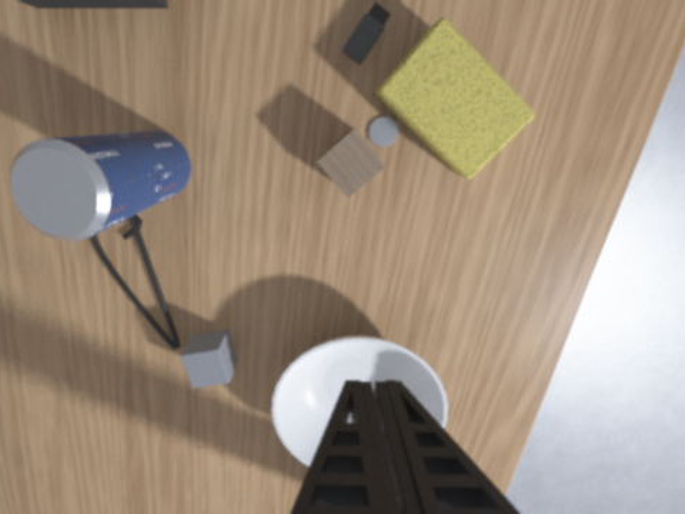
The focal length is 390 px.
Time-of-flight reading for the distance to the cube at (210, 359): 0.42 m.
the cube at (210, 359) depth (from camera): 0.42 m
